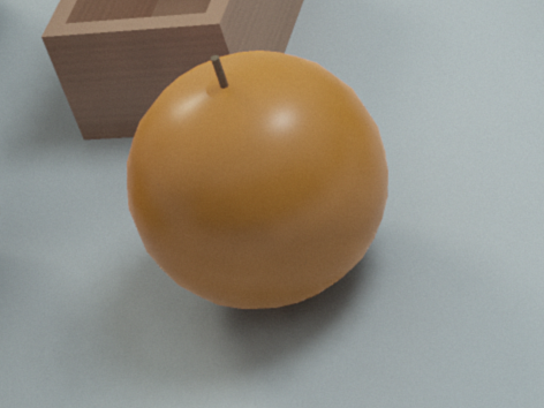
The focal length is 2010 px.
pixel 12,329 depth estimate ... 62.9 cm
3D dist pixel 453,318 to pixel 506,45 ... 12.9 cm
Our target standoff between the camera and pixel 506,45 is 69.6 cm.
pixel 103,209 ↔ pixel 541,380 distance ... 17.7 cm
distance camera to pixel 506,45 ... 67.3 cm
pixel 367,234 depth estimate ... 58 cm
